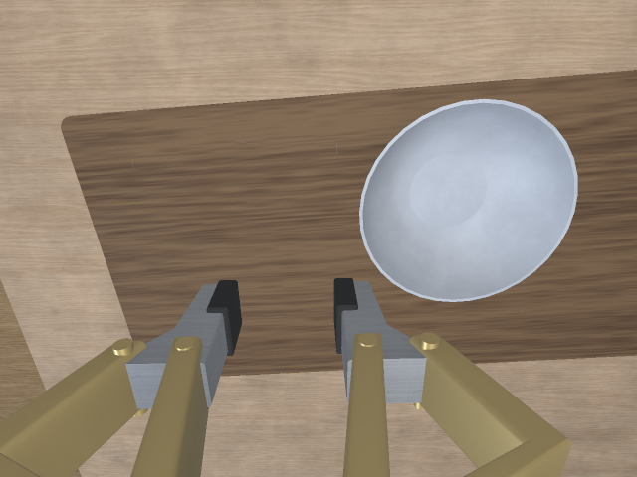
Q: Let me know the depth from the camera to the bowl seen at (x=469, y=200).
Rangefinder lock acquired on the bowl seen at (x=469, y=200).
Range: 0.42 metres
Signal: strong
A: 0.42 metres.
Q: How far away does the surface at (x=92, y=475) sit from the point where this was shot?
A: 0.622 metres.
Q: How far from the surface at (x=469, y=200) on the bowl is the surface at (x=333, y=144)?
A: 0.156 metres.
